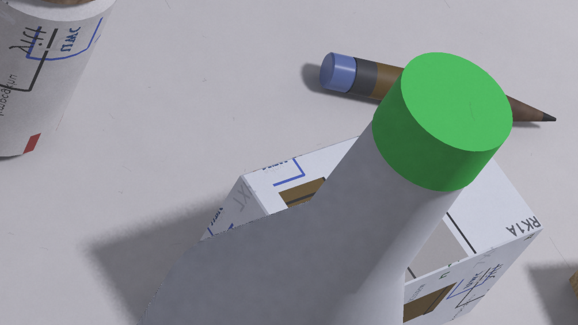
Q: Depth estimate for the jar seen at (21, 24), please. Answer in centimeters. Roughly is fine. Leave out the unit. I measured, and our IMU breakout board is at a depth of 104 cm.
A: 66
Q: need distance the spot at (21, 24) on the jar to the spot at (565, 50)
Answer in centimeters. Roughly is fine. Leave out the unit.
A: 36
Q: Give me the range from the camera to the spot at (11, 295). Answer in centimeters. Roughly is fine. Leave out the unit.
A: 69
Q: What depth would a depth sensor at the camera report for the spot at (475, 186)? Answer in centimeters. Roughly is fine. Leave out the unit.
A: 72
